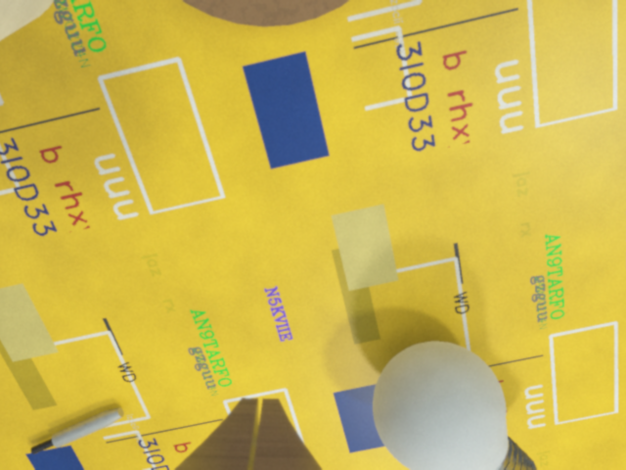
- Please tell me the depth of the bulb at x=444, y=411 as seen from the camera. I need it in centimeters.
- 21.5 cm
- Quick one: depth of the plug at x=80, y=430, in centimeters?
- 26.8 cm
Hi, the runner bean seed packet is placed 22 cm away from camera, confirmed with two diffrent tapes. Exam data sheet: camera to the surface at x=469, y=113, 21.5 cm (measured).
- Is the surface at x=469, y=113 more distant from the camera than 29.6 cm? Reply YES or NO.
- NO
